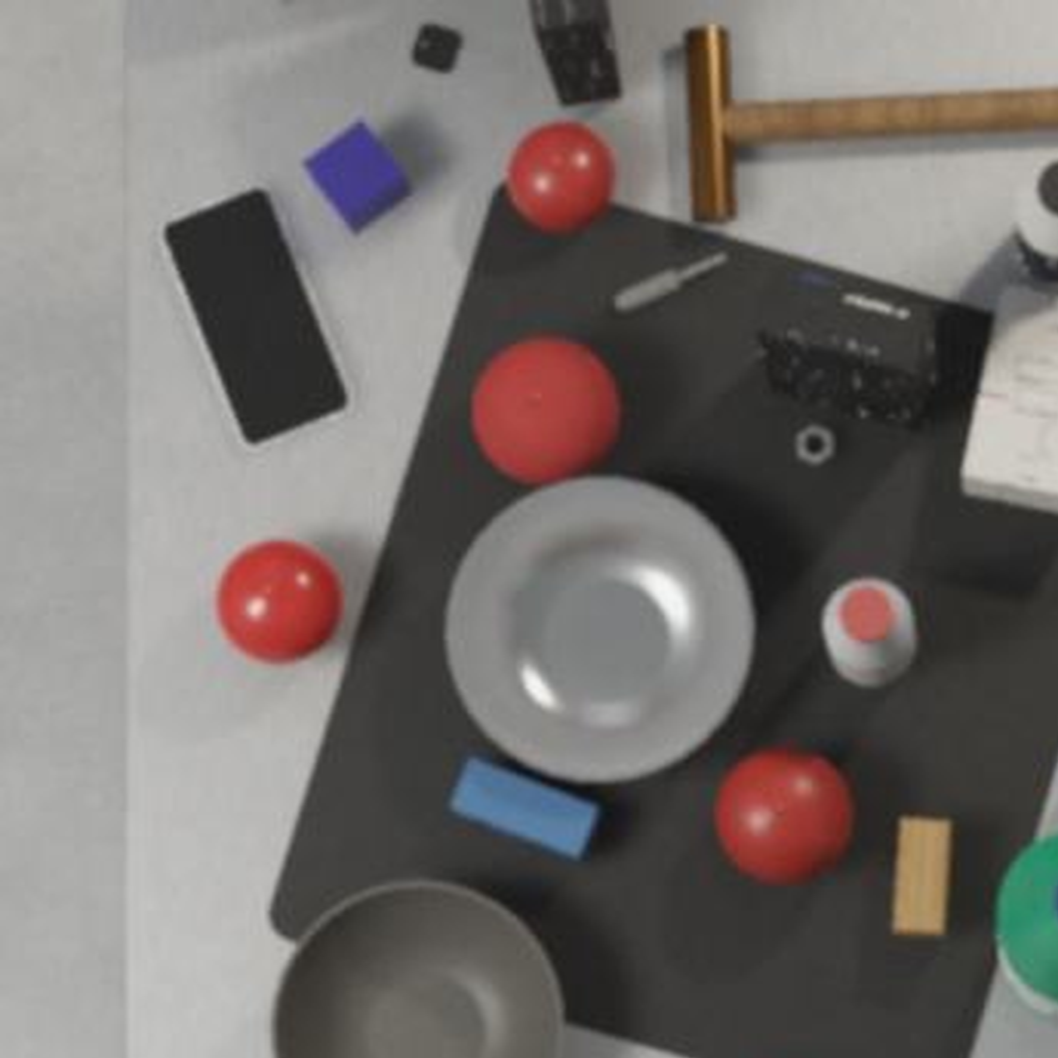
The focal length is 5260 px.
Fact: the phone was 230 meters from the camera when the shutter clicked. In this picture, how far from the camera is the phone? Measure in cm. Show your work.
230 meters can't be right, so I'll go by the picture.
Real size ≈ 14.3 cm
Opposite edges: (211, 205), (302, 433)
Size in the image = √((302 - 211)² + (433 - 205)²) = 245 px
Depth = focal length × real size / size in the image = 5260 × 14.3 / 245 = 307.0 cm
